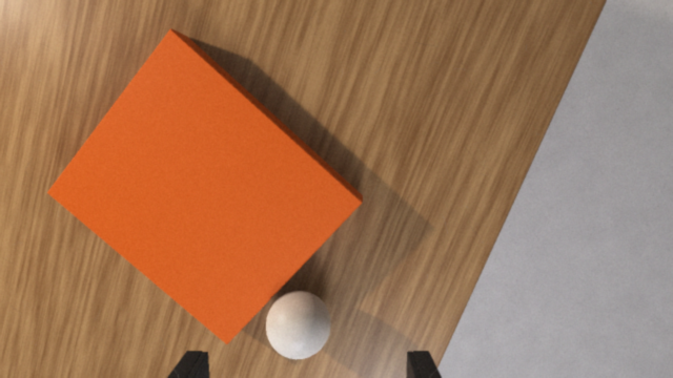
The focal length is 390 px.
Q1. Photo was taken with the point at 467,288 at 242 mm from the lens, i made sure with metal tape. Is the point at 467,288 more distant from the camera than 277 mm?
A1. no

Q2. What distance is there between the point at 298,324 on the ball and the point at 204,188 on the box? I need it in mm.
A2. 93

